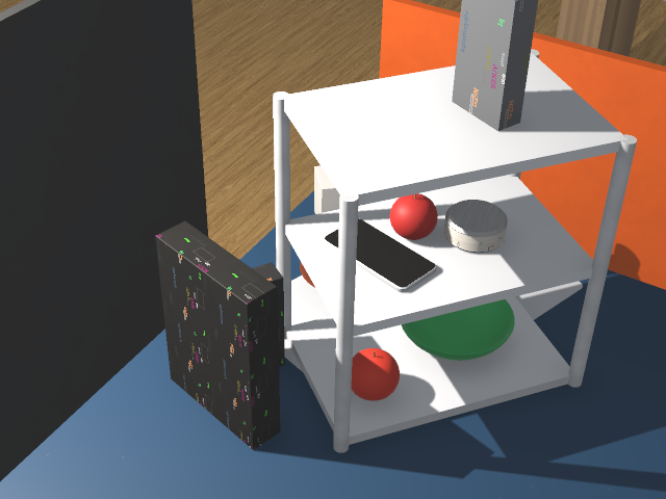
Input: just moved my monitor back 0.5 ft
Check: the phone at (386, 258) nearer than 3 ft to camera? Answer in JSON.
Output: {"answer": false}
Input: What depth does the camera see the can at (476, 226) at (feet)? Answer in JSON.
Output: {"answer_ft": 4.7}
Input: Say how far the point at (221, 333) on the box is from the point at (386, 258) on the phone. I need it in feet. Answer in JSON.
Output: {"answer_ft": 0.8}
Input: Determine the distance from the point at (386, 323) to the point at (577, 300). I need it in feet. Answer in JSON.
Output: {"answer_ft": 1.6}
